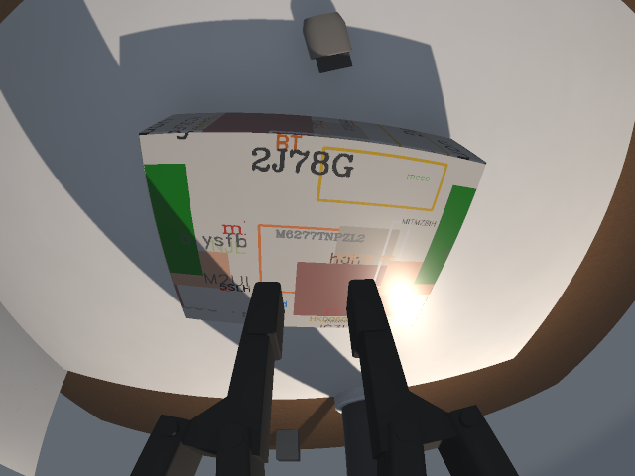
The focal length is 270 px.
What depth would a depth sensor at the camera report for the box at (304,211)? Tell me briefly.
Roughly 134 millimetres from the viewpoint.
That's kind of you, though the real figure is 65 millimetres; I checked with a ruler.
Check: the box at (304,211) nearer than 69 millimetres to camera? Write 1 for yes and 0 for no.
1
